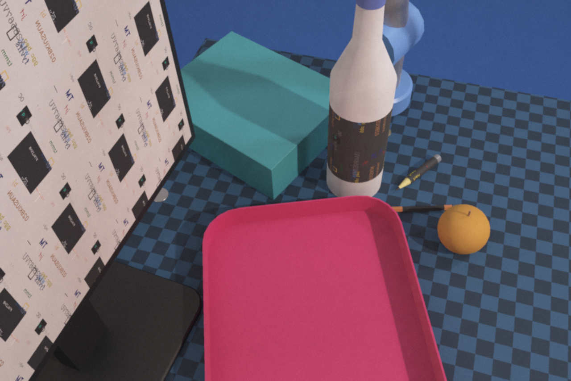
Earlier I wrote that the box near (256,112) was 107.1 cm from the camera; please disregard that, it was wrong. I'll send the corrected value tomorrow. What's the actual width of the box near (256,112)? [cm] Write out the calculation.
Distance ≈ 83.6 cm
Edge pixels: (184, 66), (321, 151)
Apparent size = √((321 − 184)² + (151 − 66)²) = 161 px
Focal length ≈ 570 px
Physical size = distance × apparent size / focal length = 83.6 × 161 / 570 = 23.6 cm
